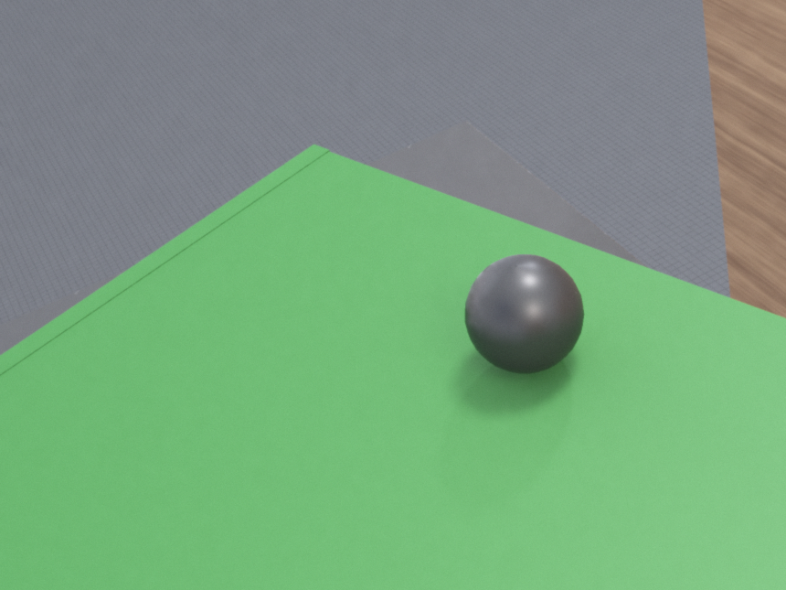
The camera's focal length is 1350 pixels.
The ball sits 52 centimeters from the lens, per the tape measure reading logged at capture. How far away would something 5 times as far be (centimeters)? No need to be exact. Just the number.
260
